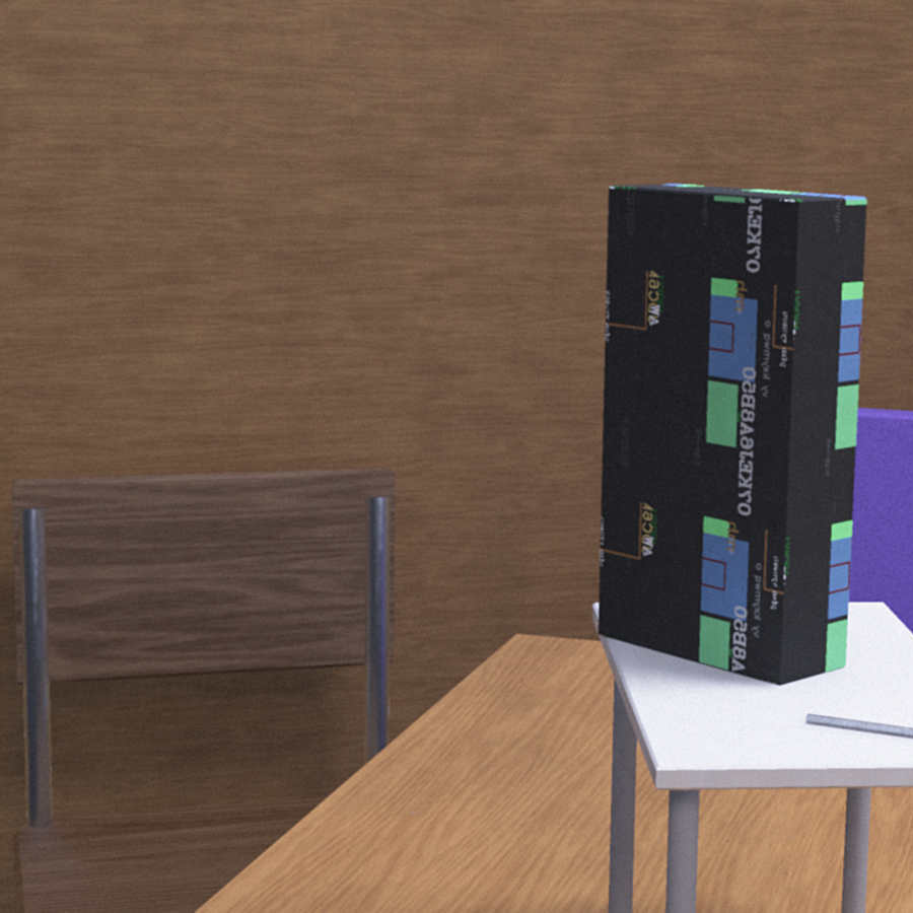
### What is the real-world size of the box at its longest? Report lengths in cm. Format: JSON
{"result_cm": 17}

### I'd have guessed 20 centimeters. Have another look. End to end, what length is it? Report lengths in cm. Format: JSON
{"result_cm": 17}

